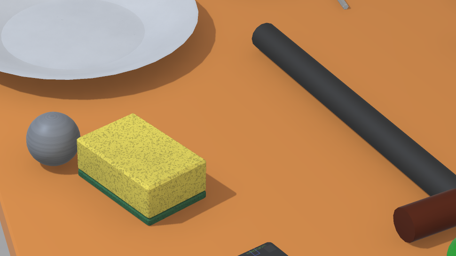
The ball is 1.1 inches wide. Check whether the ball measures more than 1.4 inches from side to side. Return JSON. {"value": false}
